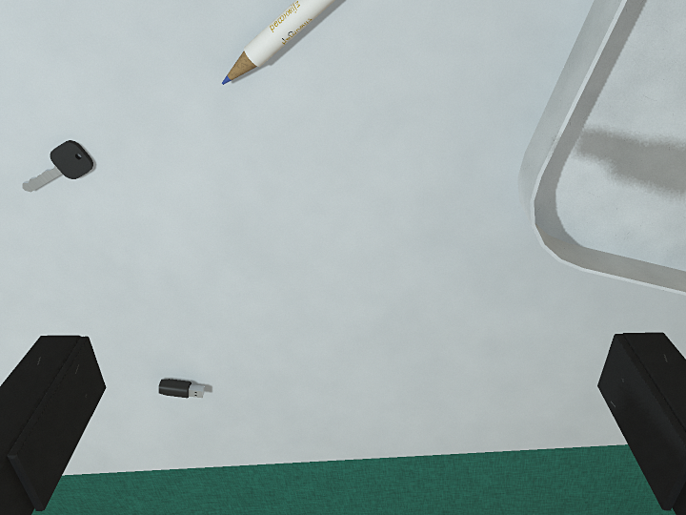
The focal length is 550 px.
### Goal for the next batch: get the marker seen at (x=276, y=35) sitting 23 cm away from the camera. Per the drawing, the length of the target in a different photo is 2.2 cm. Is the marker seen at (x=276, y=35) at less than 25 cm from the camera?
No

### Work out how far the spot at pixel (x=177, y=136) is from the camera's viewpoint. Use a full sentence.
The range from the camera to the spot at pixel (x=177, y=136) is 34.5 cm.

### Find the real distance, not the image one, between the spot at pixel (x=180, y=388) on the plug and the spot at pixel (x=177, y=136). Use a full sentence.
A straight line from the spot at pixel (x=180, y=388) on the plug to the spot at pixel (x=177, y=136) would be 21.8 cm long.

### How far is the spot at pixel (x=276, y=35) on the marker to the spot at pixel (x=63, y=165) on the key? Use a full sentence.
Taking depth into account, the spot at pixel (x=276, y=35) on the marker and the spot at pixel (x=63, y=165) on the key are 16.9 cm apart.

